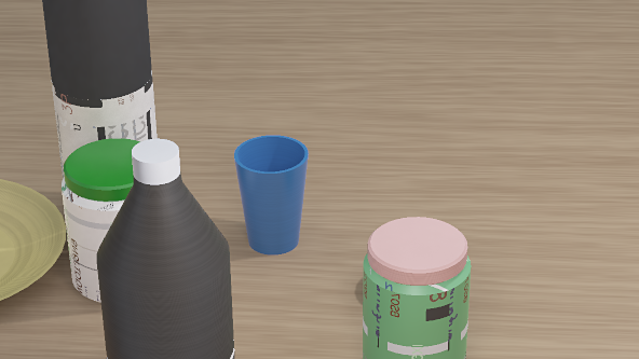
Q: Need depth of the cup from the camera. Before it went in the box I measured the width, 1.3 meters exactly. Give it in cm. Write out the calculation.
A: 1.3 meters can't be right, so I'll go by the picture.
Actual span ≈ 5.5 cm
Endpoints: (241, 195), (303, 195)
Span in the image = 303 − 241 = 62 px
Focal length ≈ 1690 px
Distance from the camera = focal length × actual span ÷ span in the image = 1690 × 5.5 ÷ 62 = 149.9 cm
